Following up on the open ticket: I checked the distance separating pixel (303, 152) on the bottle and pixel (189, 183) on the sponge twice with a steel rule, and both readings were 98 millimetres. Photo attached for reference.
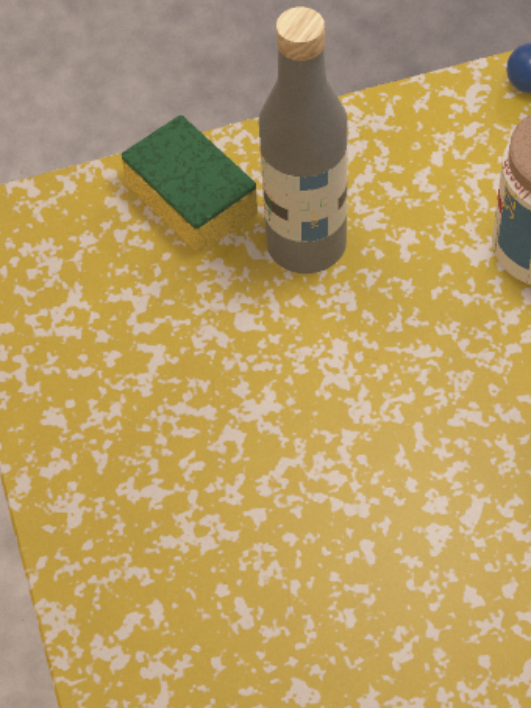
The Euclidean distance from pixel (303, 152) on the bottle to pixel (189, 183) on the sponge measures 98 millimetres.
